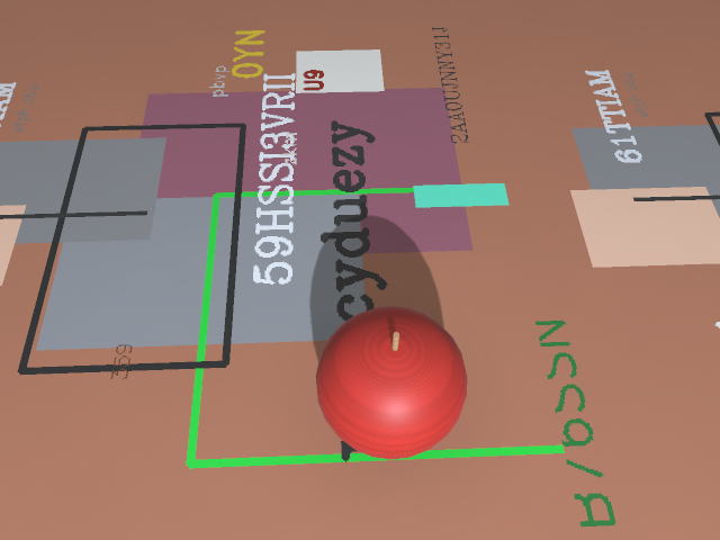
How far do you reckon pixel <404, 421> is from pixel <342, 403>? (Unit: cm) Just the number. 2.5
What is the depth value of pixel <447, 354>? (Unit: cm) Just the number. 27.2
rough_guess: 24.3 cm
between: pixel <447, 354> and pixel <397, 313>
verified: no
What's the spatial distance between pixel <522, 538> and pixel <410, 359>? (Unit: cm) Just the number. 9.1
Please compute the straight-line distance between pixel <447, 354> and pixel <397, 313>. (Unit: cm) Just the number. 2.6
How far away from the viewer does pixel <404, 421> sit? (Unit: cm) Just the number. 26.1
